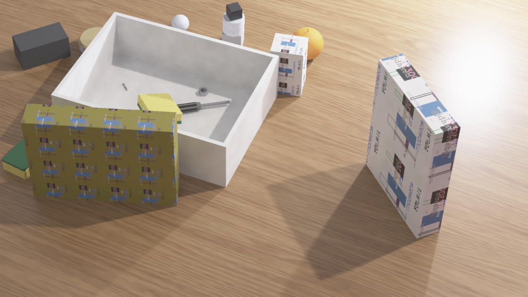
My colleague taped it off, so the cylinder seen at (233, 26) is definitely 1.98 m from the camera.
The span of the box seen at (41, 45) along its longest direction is 0.1 m.
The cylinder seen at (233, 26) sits 1.98 m from the camera.
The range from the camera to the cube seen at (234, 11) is 1.97 m.
